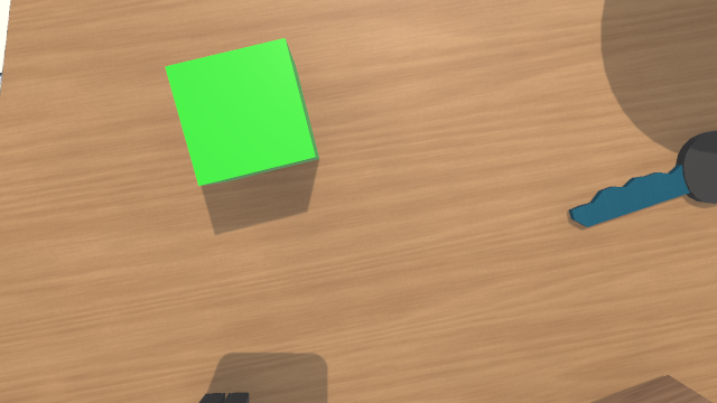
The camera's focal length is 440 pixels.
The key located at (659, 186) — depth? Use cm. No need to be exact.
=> 12
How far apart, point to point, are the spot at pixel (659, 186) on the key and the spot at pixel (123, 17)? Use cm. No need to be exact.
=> 15
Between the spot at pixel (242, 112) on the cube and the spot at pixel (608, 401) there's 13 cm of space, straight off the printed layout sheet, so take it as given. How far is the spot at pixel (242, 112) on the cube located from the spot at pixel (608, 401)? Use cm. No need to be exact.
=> 13
